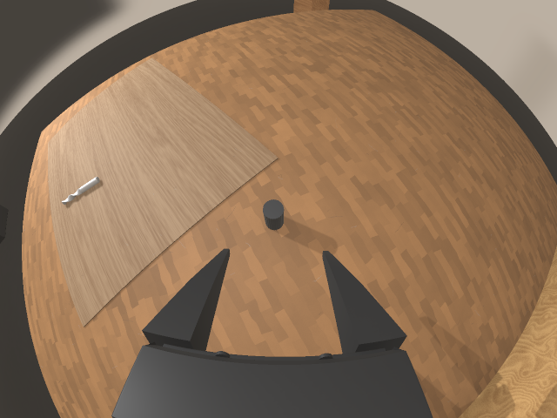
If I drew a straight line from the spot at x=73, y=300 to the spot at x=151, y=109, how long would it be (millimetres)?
306 mm
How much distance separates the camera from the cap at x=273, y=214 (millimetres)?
189 mm
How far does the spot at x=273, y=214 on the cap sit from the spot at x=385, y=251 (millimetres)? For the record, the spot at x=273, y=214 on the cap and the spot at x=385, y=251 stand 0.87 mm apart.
It looks closer to 121 mm, so I'd double-check that 0.87 mm.
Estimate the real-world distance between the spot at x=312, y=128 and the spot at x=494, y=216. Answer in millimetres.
298 mm
